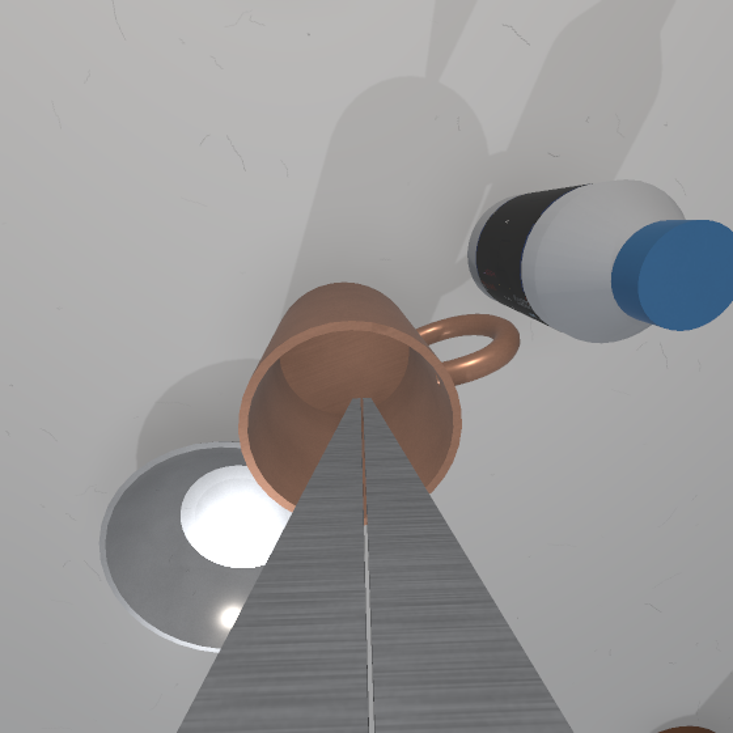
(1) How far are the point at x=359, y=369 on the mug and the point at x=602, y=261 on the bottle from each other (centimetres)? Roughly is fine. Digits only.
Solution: 14
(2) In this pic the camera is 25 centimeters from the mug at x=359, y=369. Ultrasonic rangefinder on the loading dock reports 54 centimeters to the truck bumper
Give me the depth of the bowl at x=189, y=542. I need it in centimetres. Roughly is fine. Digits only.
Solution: 27
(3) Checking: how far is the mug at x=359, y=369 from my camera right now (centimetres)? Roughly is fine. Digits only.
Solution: 25
